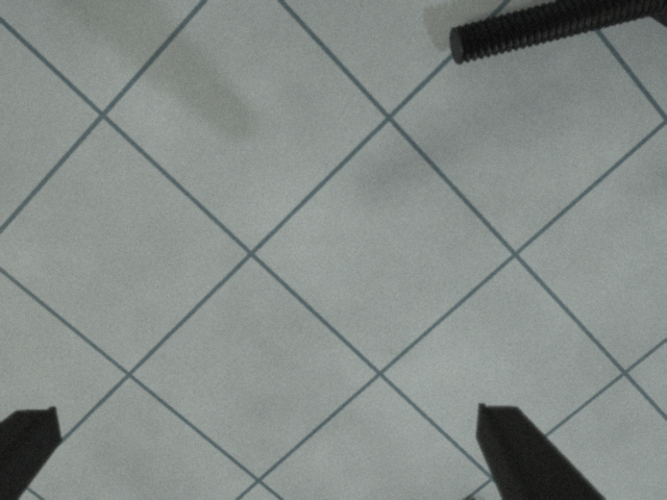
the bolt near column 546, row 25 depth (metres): 0.13
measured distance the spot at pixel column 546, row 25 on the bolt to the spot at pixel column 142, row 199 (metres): 0.12
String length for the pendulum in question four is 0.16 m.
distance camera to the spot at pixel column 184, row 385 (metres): 0.17
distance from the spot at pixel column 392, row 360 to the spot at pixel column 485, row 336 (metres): 0.03
